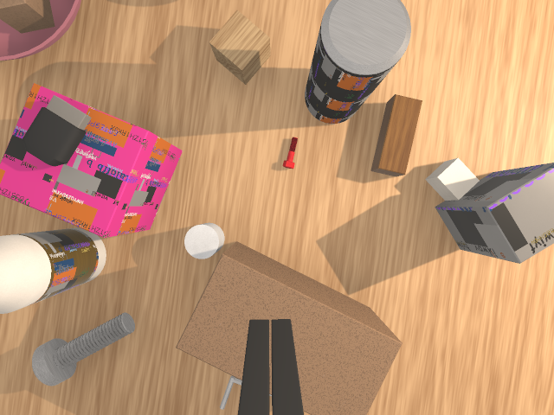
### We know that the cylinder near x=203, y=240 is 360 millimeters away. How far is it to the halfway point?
Going by the figure you gave, it's 180 millimeters.

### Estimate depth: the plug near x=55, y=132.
276 millimeters from the camera.

